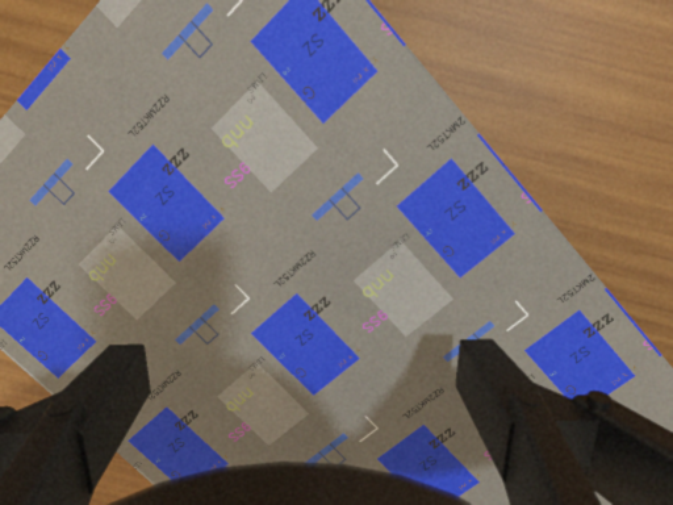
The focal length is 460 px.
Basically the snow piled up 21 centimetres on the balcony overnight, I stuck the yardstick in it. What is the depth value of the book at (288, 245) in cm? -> Along the camera's viewing axis, the book at (288, 245) is 14.8 centimetres out.
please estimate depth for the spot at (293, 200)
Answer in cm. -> Along the camera's viewing axis, the spot at (293, 200) is 14.4 centimetres out.
